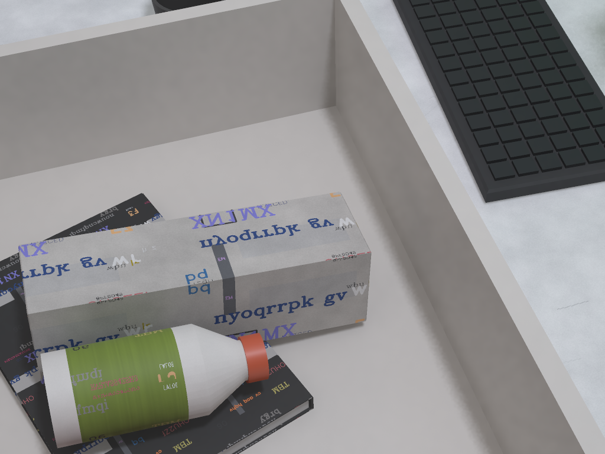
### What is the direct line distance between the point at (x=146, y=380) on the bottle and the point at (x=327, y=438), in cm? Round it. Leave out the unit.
13

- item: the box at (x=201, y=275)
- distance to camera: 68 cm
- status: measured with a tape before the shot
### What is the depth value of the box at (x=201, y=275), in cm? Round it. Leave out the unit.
68

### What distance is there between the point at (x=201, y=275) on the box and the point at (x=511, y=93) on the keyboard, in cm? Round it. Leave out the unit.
34

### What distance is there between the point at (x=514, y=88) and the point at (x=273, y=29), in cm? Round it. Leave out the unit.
21

